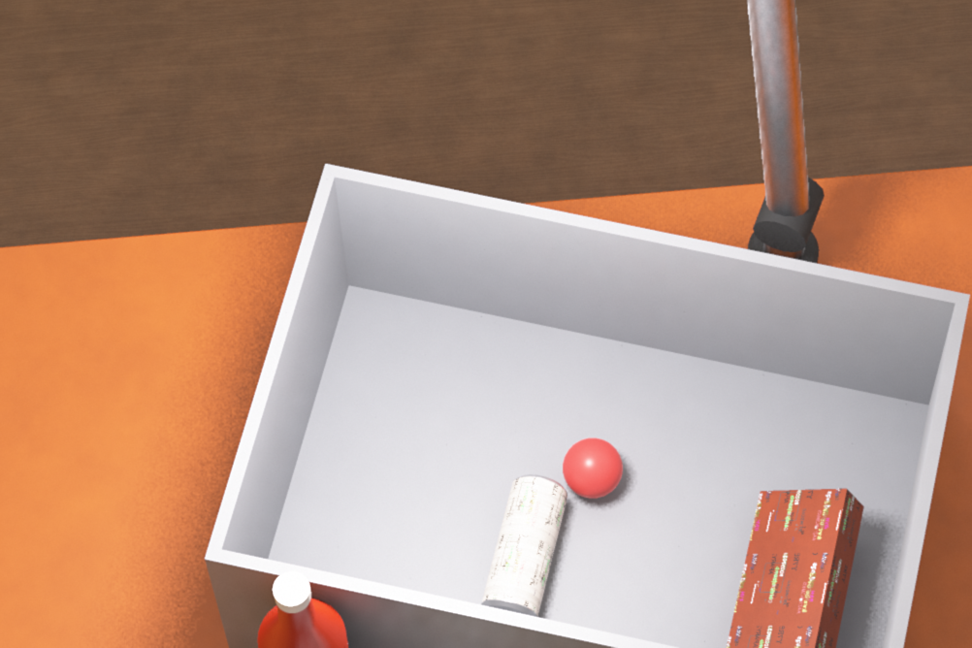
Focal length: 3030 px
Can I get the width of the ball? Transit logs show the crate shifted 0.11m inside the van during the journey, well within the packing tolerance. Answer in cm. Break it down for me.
Depth ≈ 283.4 cm
Opposite edges: (563, 468), (622, 468)
Apparent size = 622 − 563 = 59 px
True size = depth × apparent size / focal length = 283.4 × 59 / 3030 = 5.5 cm
